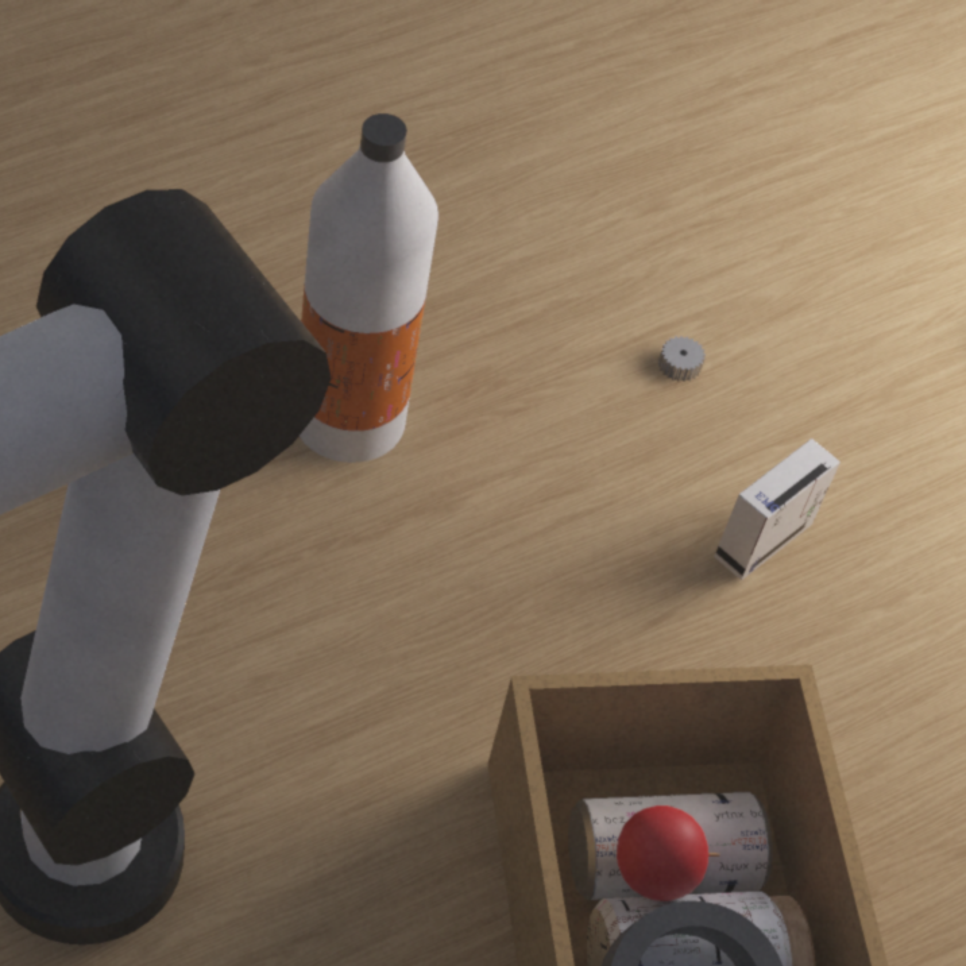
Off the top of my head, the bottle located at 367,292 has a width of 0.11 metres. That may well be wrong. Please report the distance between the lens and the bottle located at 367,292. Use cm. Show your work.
Physical span ≈ 8.4 cm
Edge pixels: (306, 280), (425, 295)
Span in the image = √((425 − 306)² + (295 − 280)²) = 120 px
Focal length ≈ 2080 px
Distance from the camera = focal length × physical span / span in the image = 2080 × 8.4 / 120 = 145.6 cm
